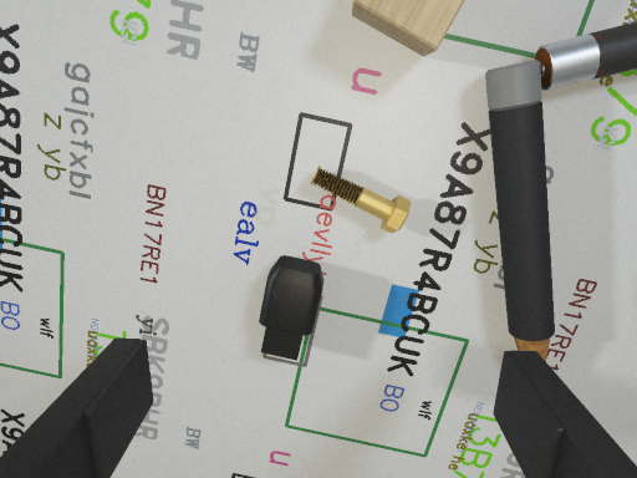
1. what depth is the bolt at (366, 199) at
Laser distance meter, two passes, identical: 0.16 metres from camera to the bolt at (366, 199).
0.16 metres from the camera.
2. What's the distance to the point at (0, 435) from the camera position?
0.22 metres.
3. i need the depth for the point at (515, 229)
The depth is 0.155 metres.
